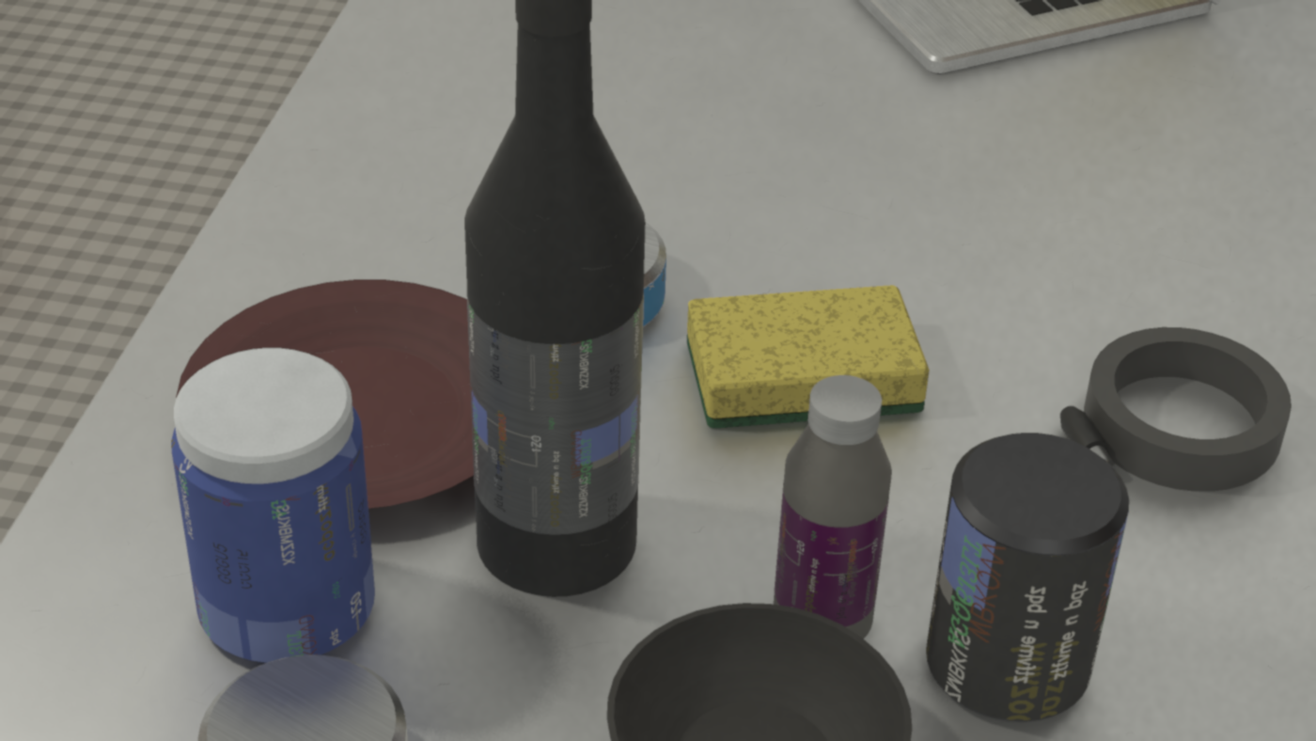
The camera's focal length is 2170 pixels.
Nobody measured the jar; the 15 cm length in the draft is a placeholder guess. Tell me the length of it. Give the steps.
Depth ≈ 94.3 cm
Opposite edges: (253, 350), (297, 655)
Apparent size = √((297 − 253)² + (655 − 350)²) = 308 px
Real size = depth × apparent size / focal length = 94.3 × 308 / 2170 = 13.4 cm
